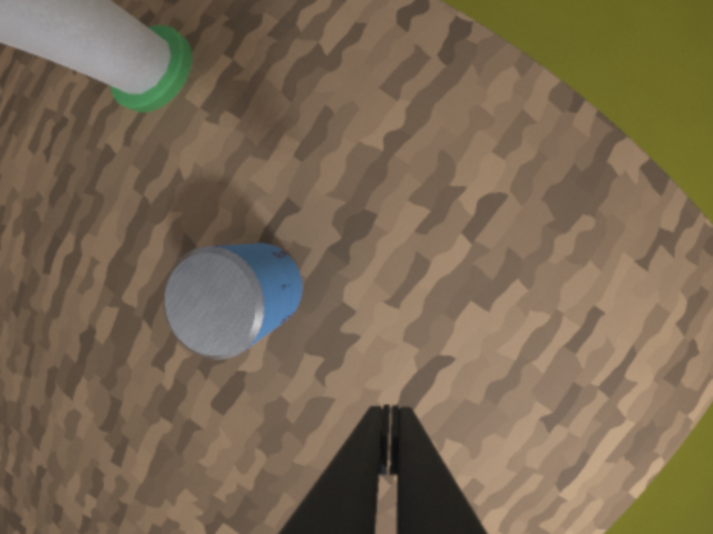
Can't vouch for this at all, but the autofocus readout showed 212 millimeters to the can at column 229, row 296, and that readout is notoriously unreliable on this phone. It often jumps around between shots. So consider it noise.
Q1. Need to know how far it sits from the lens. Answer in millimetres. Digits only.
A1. 253

